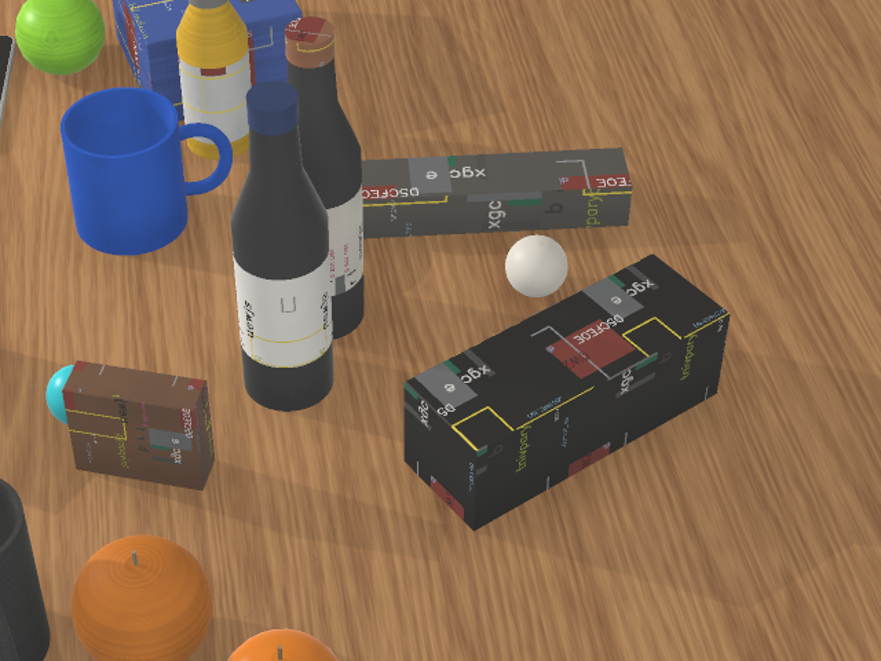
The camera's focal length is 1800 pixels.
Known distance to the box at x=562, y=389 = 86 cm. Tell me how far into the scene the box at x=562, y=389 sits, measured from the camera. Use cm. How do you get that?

Distance from the camera ≈ 86.0 cm (from the question)
No estimate is needed, so the answer is 86.0 cm.
